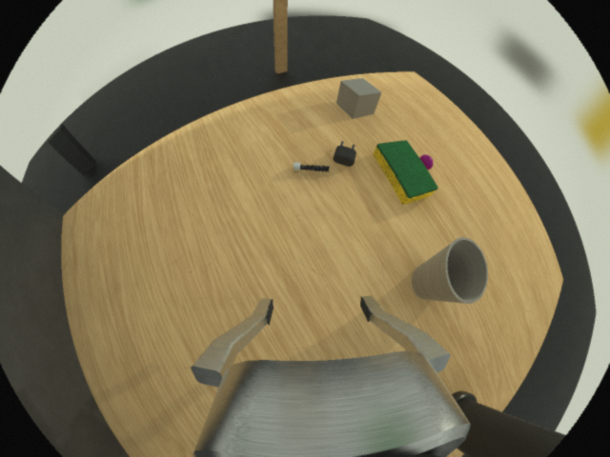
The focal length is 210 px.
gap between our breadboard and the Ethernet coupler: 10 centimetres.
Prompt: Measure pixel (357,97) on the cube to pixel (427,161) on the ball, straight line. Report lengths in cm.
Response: about 16.3 centimetres

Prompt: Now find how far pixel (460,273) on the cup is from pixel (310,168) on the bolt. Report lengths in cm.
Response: about 25.3 centimetres

